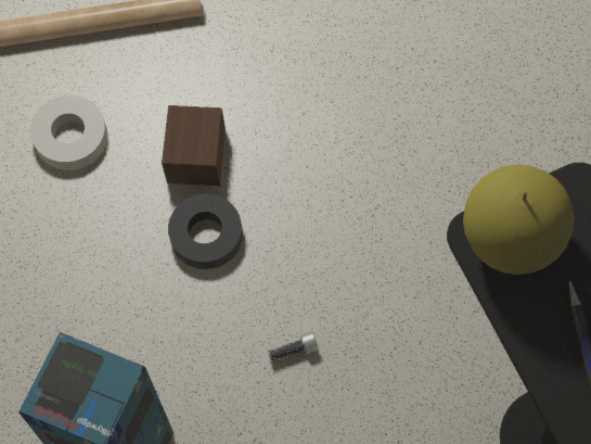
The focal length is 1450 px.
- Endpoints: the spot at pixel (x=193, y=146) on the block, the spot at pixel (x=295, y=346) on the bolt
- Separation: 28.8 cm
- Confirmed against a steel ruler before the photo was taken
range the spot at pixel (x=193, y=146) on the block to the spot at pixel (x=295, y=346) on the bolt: 28.8 cm
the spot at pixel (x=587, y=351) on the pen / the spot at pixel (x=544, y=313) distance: 5.8 cm
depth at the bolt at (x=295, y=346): 179.1 cm
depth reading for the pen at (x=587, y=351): 137.7 cm
